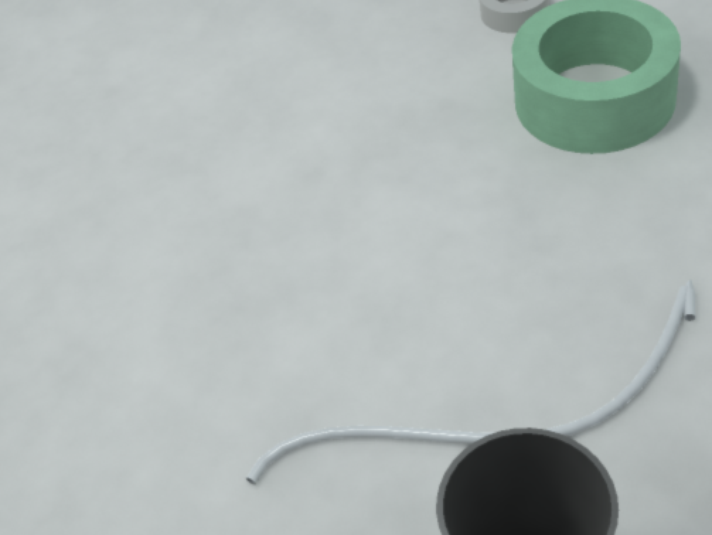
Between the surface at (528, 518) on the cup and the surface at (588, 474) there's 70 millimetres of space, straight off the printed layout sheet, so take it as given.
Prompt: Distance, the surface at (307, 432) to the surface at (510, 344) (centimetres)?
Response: 14.9 cm

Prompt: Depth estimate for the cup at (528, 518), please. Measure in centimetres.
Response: 63.4 cm

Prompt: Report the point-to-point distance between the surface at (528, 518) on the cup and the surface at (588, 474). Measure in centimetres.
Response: 7 cm

